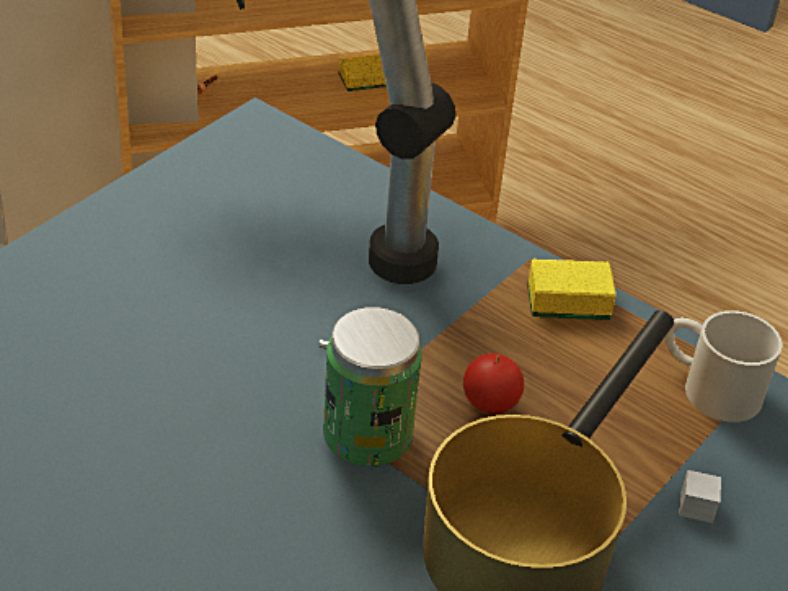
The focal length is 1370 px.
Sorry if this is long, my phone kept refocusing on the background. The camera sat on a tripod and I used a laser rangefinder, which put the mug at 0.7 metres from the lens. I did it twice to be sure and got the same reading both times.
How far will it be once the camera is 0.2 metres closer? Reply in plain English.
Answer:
That would be 0.5 metres.
